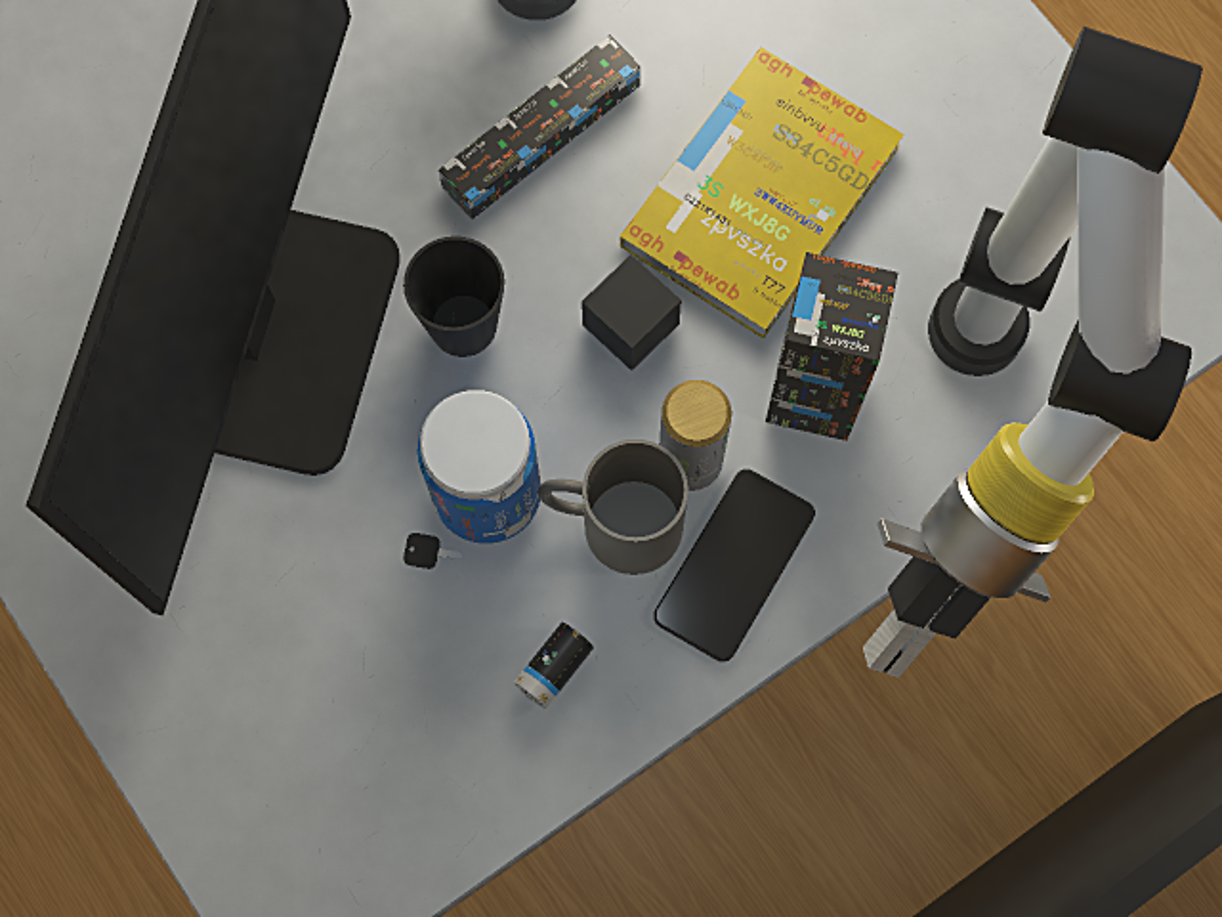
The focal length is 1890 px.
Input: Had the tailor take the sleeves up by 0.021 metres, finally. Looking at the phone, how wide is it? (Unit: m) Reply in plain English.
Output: The phone has a width of 0.07 metres.
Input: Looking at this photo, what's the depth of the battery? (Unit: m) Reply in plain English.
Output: Measured from the camera, the battery is 1.47 metres away.
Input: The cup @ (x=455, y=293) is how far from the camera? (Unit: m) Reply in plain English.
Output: The z-distance from the camera to the cup @ (x=455, y=293) is 1.58 metres.
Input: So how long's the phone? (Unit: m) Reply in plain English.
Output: The overall length of the phone works out to 0.15 metres.
